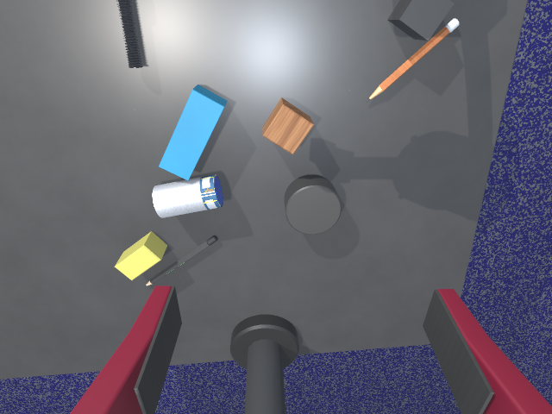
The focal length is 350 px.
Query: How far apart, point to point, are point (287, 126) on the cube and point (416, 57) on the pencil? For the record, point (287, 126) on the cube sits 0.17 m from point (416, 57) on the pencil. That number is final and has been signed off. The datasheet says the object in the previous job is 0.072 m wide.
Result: 0.17 m
